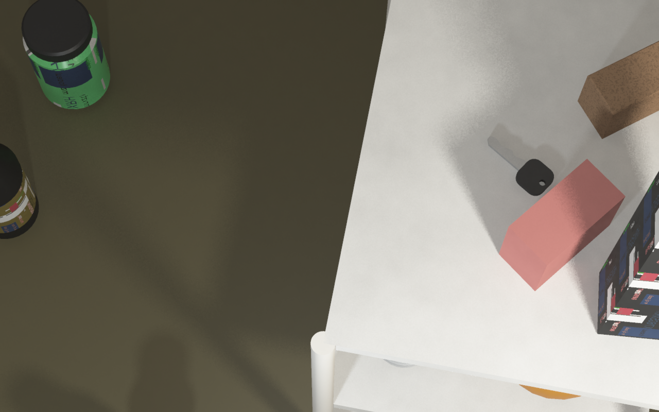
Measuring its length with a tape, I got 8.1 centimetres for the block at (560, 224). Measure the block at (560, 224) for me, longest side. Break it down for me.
Real size ≈ 8.1 cm, as given
Answer: 8.1 cm
